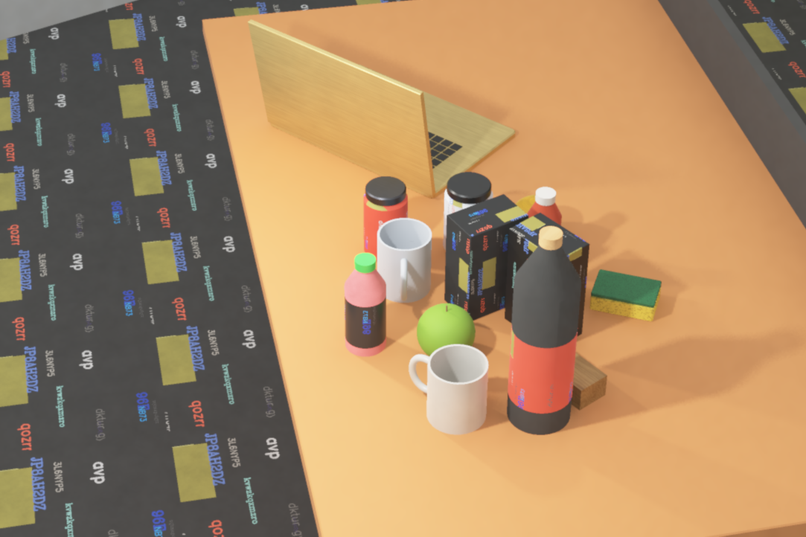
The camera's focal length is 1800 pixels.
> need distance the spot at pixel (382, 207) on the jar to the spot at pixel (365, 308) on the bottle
Looks like 0.7 feet.
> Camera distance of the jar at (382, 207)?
Estimated at 8.8 feet.
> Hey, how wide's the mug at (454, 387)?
Something like 0.3 feet.
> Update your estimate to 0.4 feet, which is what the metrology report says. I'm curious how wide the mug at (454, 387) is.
0.4 feet
